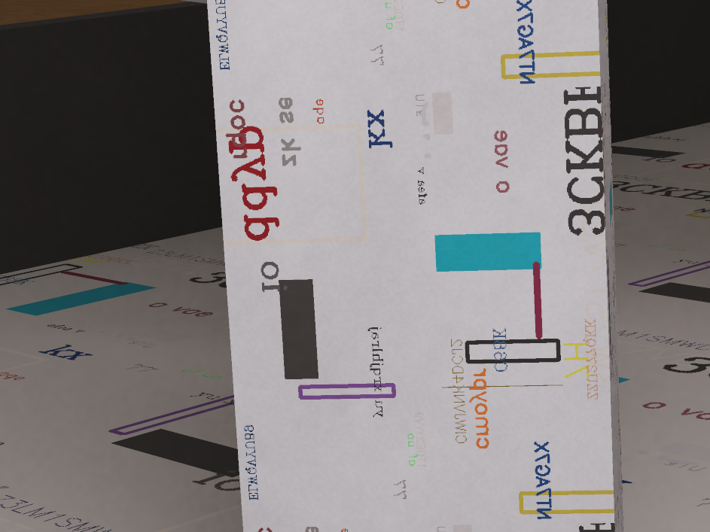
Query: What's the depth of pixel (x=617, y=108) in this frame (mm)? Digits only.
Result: 1243
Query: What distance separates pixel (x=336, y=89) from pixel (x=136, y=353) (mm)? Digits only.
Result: 414
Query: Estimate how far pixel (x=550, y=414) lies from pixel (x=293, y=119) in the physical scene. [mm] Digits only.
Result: 75
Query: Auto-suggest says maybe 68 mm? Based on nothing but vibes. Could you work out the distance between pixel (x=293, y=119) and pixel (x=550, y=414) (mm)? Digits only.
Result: 75
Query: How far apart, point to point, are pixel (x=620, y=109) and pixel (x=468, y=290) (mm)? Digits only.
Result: 843
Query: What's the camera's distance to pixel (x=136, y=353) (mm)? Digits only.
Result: 813
